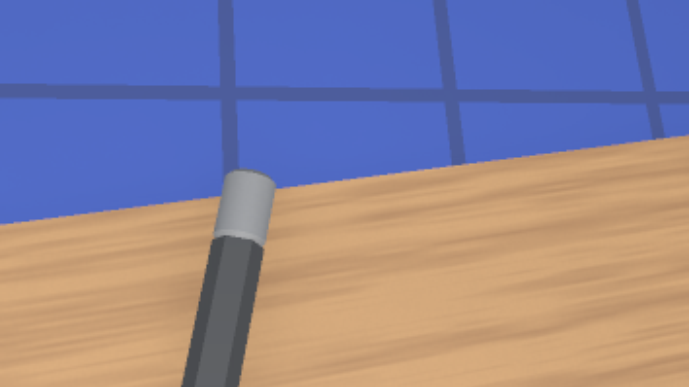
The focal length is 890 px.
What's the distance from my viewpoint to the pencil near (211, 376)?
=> Around 147 mm.
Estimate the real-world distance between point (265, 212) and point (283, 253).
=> That's roughly 10 mm.
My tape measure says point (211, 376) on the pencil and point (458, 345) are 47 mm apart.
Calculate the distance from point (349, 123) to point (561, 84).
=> 48 mm
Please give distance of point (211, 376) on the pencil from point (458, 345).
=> It comes to 47 mm.
